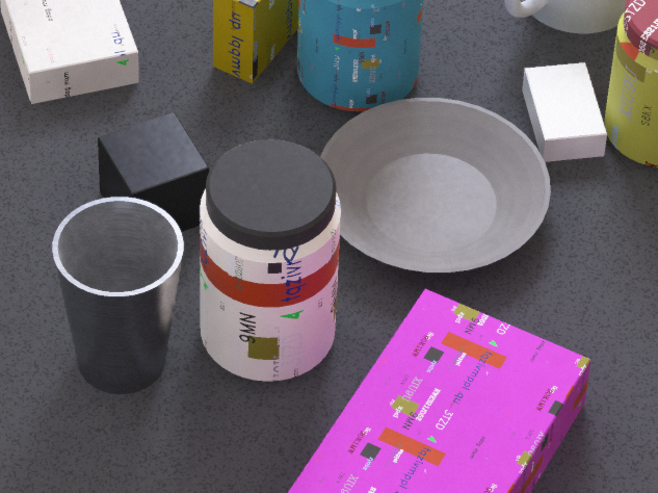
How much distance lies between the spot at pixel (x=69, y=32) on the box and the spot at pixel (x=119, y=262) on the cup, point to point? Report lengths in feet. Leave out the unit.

0.7

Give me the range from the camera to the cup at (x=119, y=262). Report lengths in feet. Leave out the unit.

5.6

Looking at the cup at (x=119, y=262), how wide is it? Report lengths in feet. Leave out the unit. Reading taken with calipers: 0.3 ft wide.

0.3

